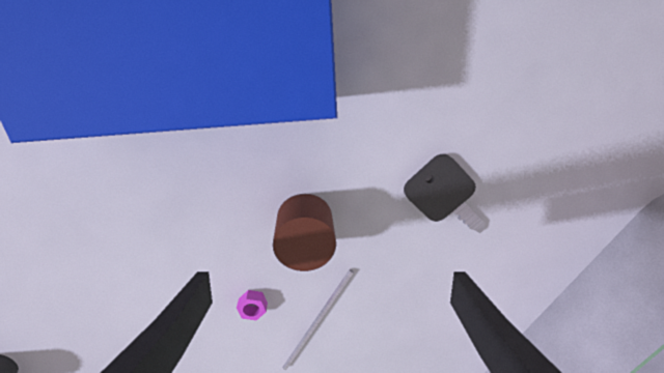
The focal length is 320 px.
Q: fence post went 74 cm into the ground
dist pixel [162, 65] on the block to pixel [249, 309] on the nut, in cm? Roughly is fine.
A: 12 cm
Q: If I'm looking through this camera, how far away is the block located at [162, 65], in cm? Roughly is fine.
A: 8 cm
